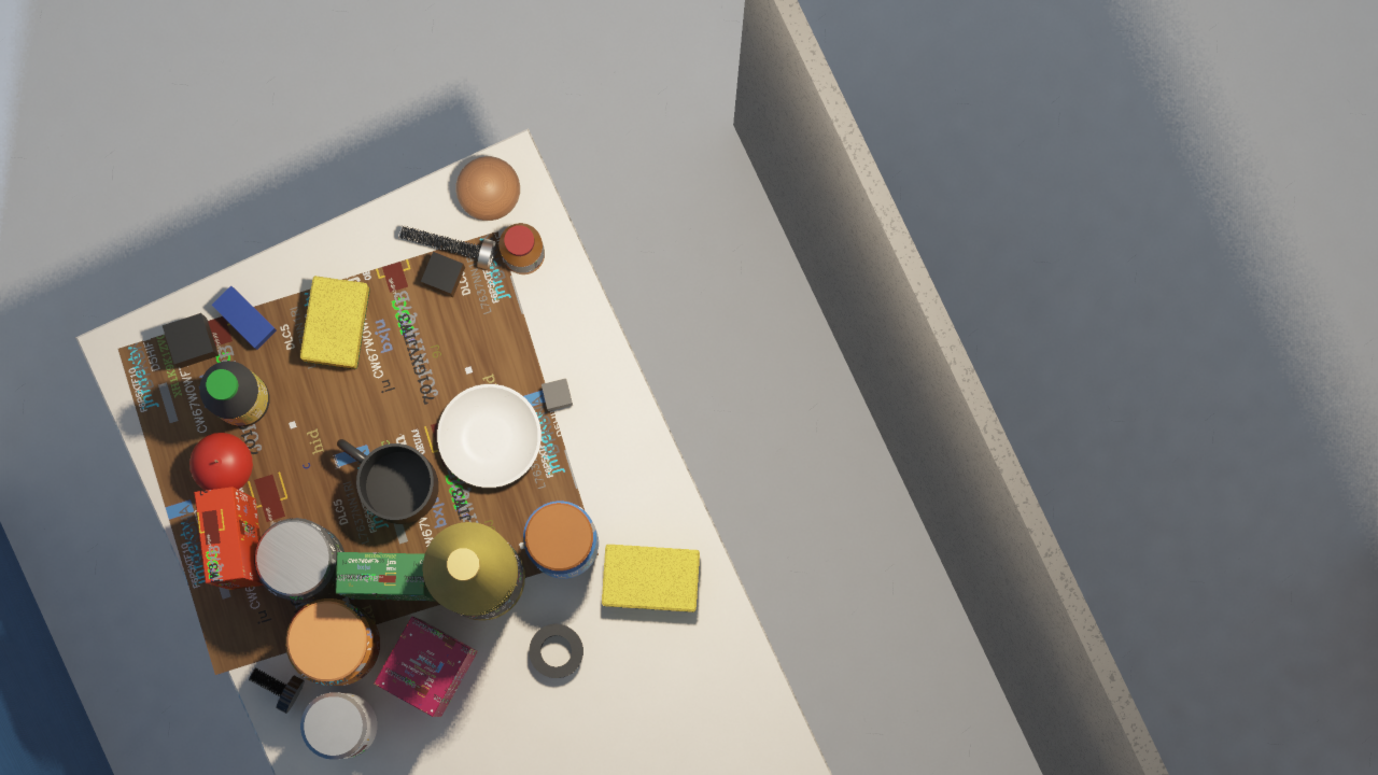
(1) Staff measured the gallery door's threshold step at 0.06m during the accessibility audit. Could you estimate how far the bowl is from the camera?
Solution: 3.43m.
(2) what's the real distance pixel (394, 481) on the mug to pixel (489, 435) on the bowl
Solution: Roughly 0.11m in a straight line.
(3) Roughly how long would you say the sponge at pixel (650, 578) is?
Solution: It's about 0.1m long.
